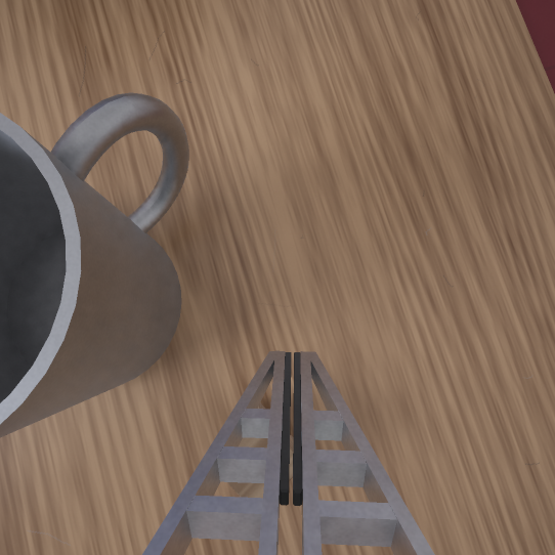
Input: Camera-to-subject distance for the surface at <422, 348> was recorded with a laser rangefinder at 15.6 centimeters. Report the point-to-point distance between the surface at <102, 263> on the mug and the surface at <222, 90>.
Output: 12.3 centimeters
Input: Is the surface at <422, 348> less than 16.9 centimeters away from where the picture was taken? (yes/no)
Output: yes
